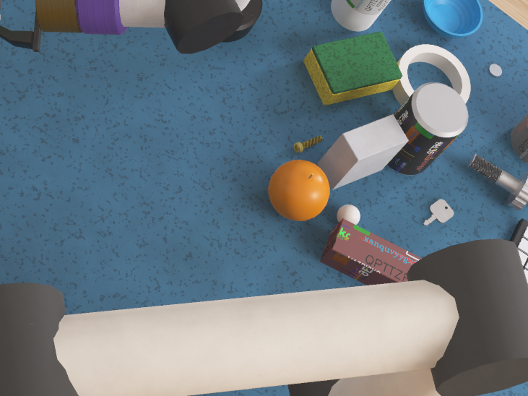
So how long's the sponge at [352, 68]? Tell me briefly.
Somewhere around 0.11 m.

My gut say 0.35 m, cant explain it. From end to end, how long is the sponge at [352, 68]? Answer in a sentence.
My estimate is 0.11 m.

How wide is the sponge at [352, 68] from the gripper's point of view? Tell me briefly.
Approximately 0.07 m.

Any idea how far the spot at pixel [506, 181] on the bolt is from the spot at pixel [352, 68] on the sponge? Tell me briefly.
Estimated: 0.24 m.

